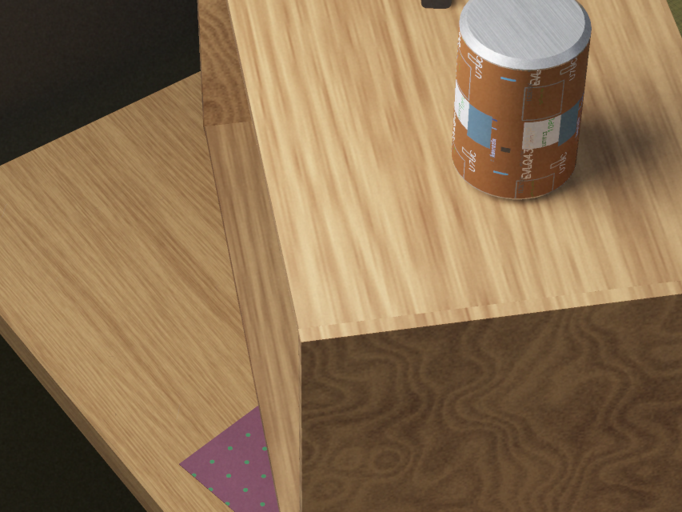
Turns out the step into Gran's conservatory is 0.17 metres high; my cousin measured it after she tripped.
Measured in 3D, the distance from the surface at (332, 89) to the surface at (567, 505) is 0.29 metres.
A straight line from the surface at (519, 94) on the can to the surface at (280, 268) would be 0.44 metres long.
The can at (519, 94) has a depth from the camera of 1.3 metres.
